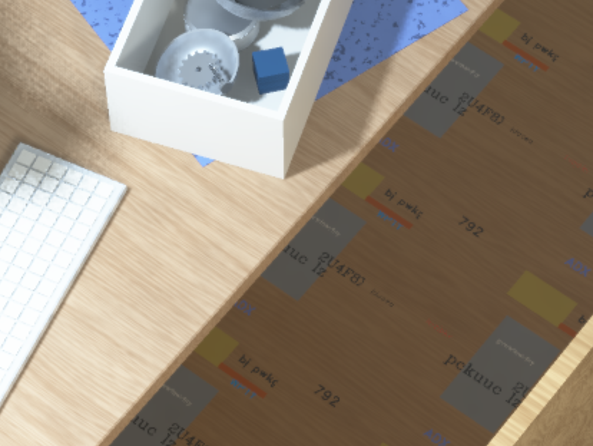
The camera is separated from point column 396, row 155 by 4 m.
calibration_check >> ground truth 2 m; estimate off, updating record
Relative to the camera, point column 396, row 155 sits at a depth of 2 m.
